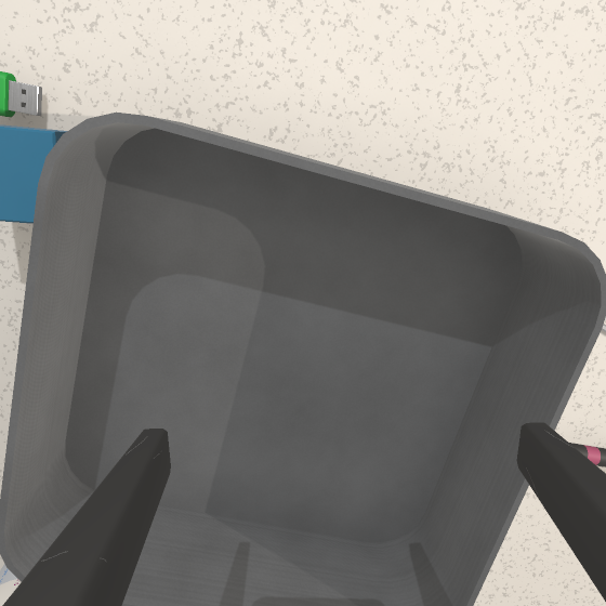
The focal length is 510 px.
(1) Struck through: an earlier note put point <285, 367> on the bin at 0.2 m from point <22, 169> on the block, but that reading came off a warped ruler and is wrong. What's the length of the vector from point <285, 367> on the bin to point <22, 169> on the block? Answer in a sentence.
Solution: A straight line from point <285, 367> on the bin to point <22, 169> on the block would be 0.148 m long.
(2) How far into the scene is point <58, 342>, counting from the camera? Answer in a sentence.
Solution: The depth of point <58, 342> is 0.223 m.
